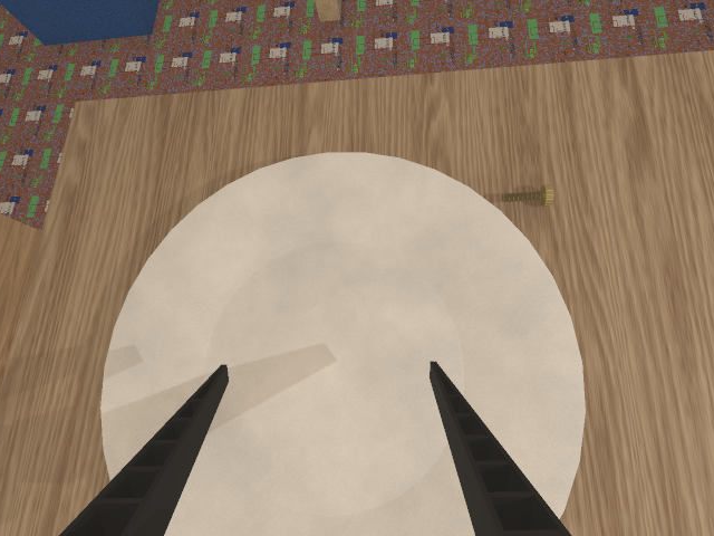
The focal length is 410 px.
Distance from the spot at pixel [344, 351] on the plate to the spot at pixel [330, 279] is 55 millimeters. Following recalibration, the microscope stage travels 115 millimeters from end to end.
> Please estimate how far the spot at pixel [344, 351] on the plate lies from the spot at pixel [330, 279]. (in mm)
It comes to 55 millimeters.
